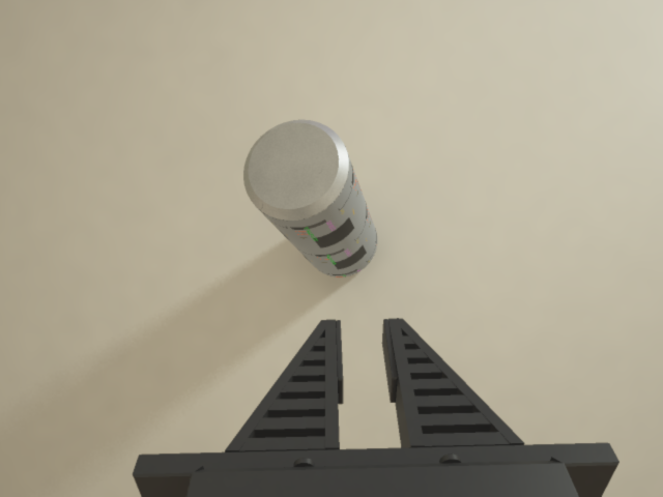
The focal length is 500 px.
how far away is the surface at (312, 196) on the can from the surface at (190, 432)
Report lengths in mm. 213
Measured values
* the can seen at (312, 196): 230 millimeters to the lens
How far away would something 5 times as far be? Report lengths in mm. 1150
